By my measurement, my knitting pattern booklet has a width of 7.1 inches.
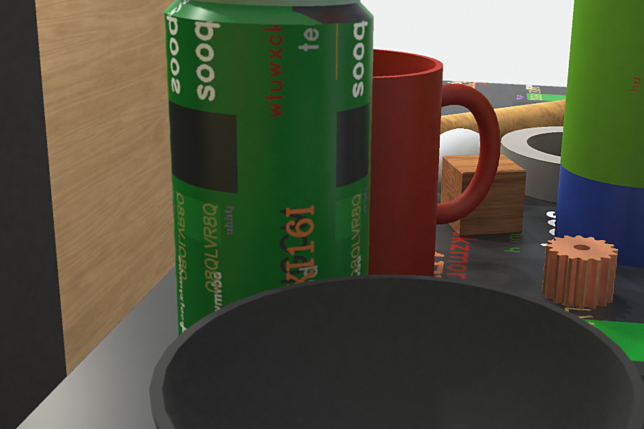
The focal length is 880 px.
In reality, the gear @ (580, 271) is 1.2 inches wide.
